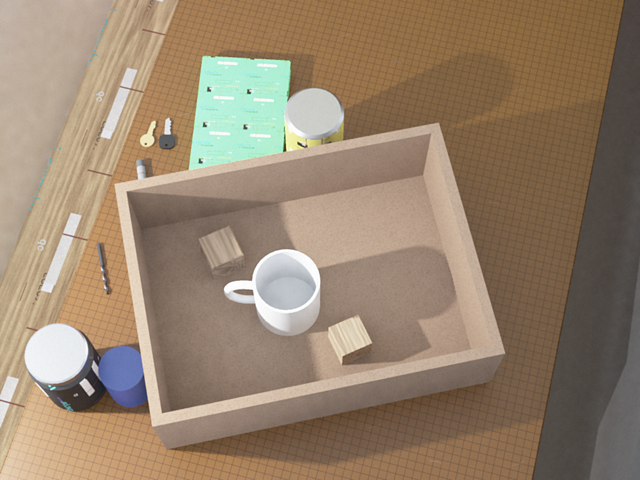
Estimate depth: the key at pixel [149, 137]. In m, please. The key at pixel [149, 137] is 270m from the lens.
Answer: I think there's been a mix-up: it looks like 1.47m, not 270m.
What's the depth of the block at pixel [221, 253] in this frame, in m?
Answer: 1.36m.
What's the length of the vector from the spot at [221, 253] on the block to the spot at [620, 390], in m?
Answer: 0.5m.
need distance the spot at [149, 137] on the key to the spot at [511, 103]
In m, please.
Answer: 0.49m.
